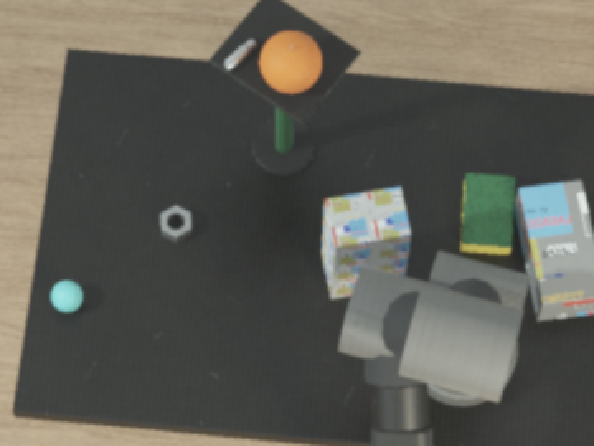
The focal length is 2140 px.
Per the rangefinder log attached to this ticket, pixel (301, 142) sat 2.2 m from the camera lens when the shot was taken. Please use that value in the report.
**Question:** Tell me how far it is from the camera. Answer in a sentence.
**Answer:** It's 2.2 m.

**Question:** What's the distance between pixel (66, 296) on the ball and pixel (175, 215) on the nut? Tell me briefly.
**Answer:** 0.14 m

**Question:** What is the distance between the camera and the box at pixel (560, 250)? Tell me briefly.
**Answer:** 2.11 m from the camera.

